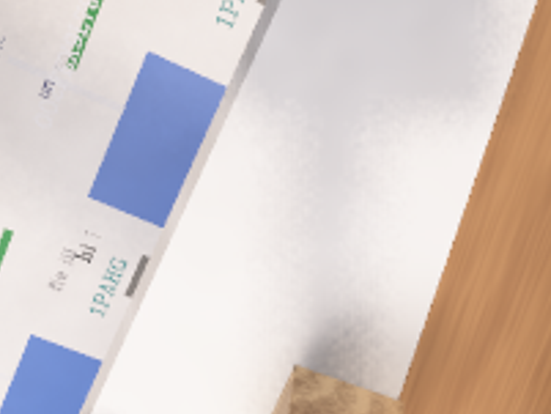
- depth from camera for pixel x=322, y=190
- Depth: 158 millimetres.
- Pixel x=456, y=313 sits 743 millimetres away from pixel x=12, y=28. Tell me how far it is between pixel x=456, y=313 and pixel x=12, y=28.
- Straight line: 743 millimetres.
